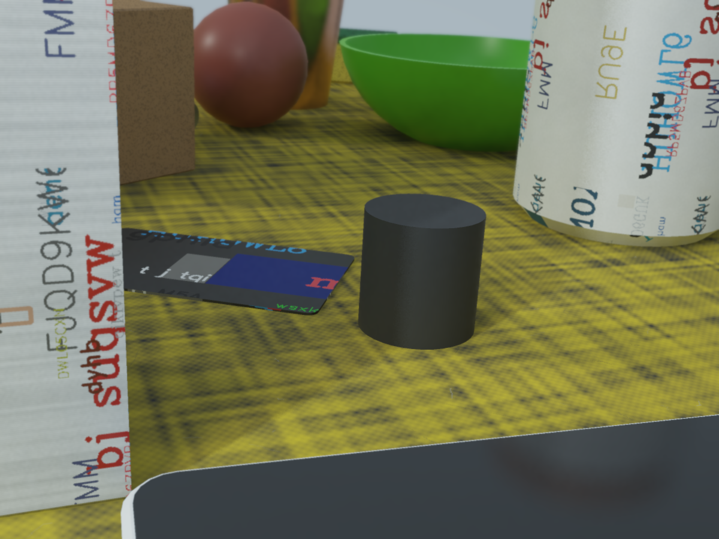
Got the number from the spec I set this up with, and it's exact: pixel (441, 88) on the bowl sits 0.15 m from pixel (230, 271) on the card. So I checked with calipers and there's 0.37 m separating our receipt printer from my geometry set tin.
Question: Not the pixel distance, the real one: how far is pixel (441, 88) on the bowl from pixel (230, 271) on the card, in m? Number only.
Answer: 0.15

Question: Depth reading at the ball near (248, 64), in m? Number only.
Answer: 0.37

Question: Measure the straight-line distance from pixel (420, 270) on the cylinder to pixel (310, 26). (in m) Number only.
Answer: 0.28

